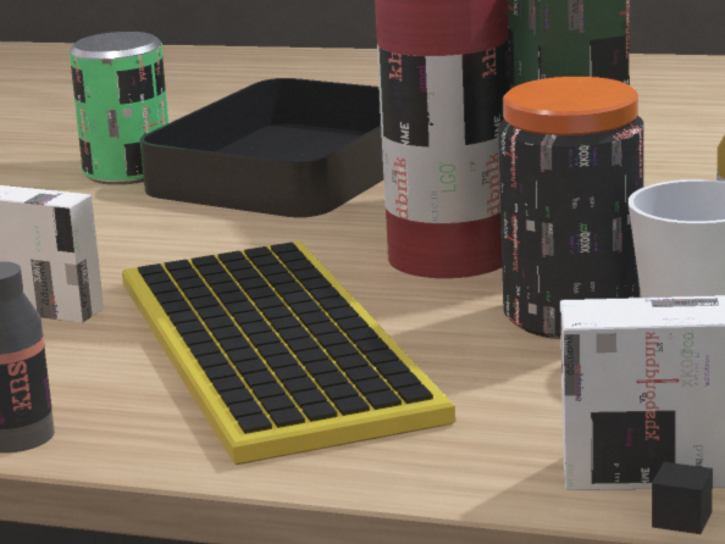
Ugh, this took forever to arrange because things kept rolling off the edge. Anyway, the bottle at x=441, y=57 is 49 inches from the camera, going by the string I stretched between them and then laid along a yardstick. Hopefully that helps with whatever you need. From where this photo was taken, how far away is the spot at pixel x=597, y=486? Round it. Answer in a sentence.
The camera is 39 inches from the spot at pixel x=597, y=486.
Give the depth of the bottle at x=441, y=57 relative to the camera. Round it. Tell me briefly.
49 inches.
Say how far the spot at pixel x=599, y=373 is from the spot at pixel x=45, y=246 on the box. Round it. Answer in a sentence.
I get 17 inches.
